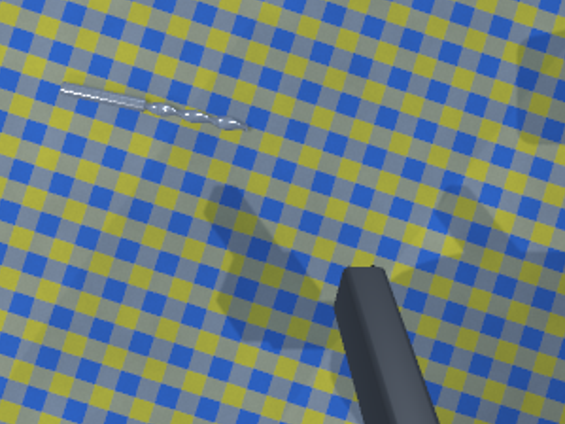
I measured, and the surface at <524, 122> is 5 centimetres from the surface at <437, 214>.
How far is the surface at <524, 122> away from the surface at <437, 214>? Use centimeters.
5 cm
